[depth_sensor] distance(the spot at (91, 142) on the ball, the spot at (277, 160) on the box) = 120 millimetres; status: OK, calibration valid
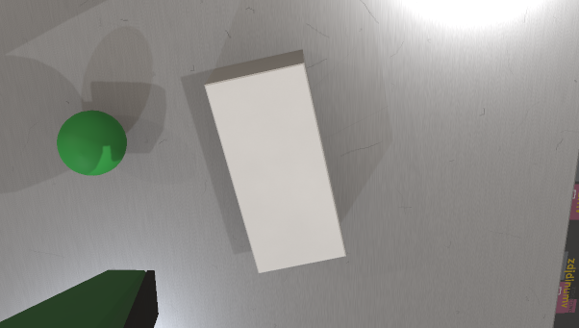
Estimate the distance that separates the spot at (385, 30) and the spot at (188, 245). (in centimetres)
22.1
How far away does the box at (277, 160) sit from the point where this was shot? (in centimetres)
35.2
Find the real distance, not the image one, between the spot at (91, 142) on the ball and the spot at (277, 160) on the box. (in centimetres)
12
